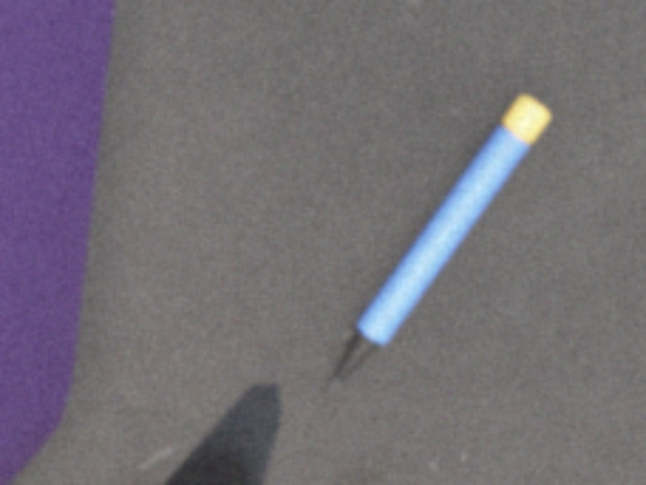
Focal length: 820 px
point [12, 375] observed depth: 199mm.
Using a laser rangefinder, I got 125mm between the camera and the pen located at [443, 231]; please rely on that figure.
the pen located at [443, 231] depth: 125mm.
